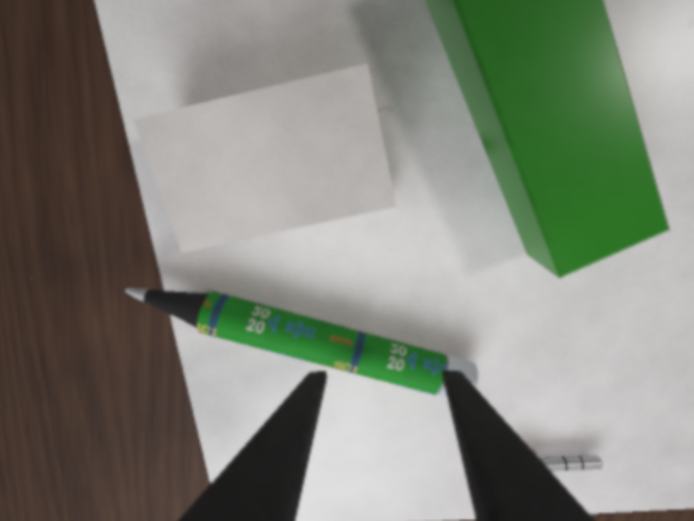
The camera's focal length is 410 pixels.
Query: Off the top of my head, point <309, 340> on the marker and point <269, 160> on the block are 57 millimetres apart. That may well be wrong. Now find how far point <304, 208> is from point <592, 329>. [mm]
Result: 132
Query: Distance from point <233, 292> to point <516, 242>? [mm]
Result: 119
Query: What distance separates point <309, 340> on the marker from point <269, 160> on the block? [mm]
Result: 69
